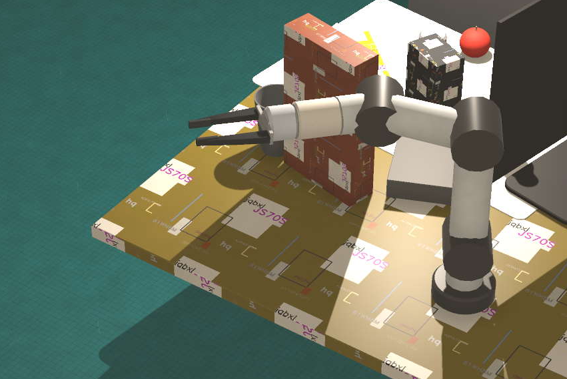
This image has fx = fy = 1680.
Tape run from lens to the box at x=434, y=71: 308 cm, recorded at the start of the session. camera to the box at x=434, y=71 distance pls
308 cm.
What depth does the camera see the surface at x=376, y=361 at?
270 cm.
